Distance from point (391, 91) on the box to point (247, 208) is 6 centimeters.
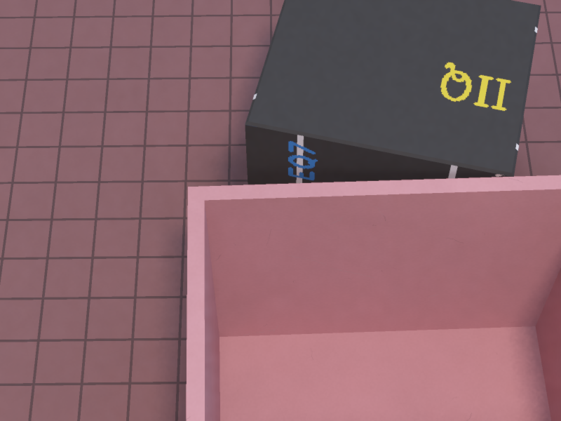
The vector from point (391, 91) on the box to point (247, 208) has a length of 6 centimeters.
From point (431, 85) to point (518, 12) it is 4 centimeters.
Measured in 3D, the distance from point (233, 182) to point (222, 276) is 8 centimeters.
